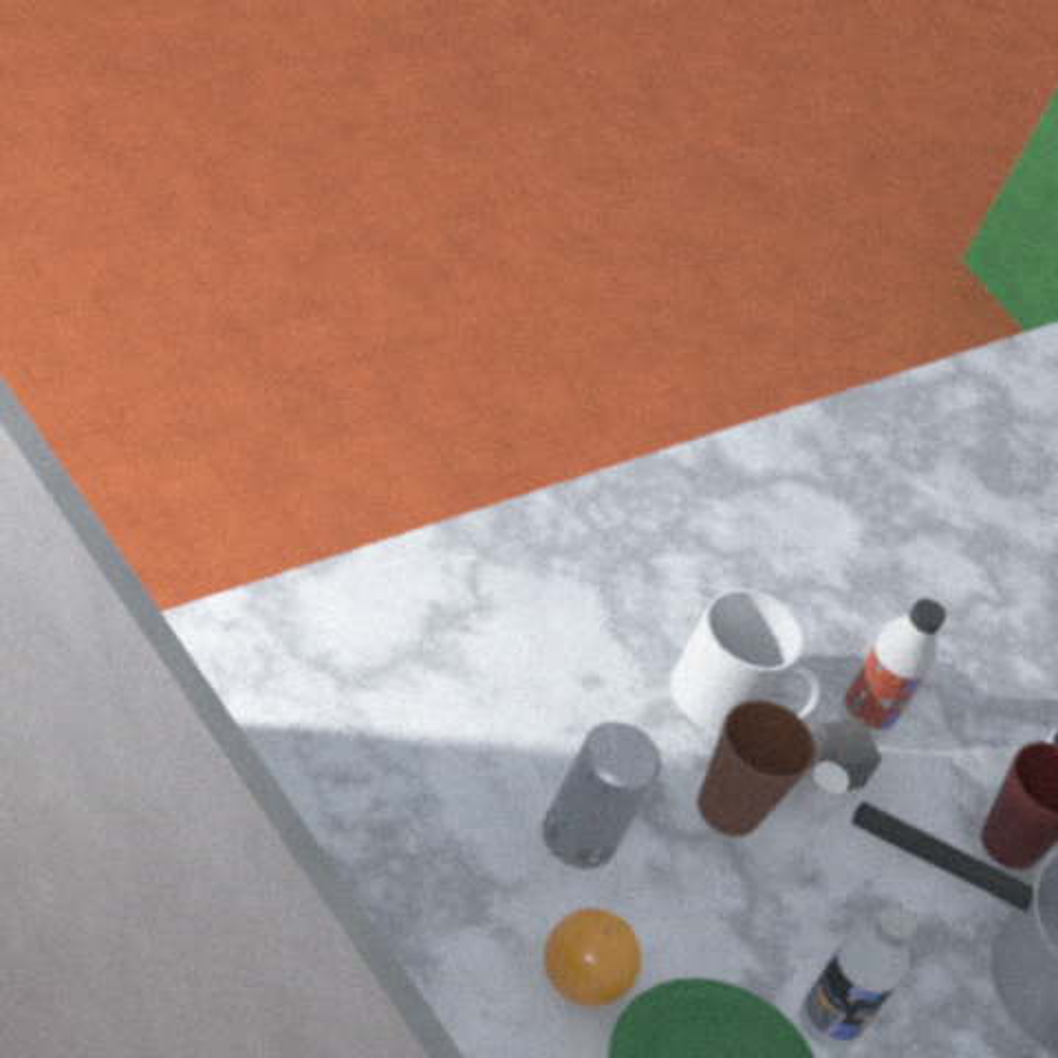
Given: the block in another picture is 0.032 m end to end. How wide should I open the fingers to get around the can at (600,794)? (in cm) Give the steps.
Distance ~ 233.5 cm
Edge pixels: (564, 777), (635, 813)
Span in pixels = sqrt((635 - 564)**2 + (813 - 777)**2) = 80 px
Focal length ~ 2900 px
Real span = distance * span in pixels / focal length = 233.5 * 80 / 2900 = 6.4 cm
